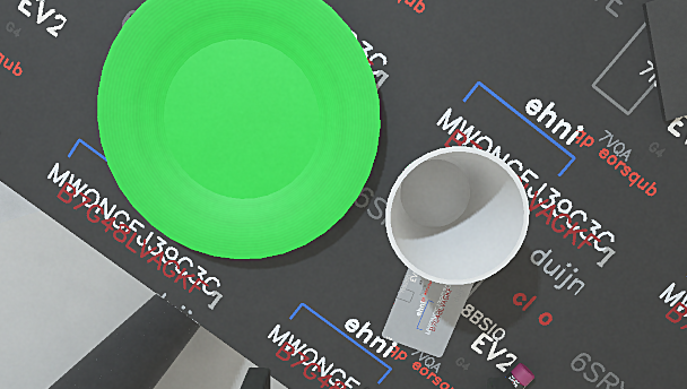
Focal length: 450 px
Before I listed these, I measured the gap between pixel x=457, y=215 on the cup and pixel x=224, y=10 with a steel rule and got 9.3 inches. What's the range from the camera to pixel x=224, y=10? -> 12.8 inches.
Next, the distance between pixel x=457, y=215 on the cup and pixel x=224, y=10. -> 9.3 inches.
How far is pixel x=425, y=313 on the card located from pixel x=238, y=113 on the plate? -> 8.8 inches.
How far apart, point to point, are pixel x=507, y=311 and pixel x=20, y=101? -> 17.1 inches.
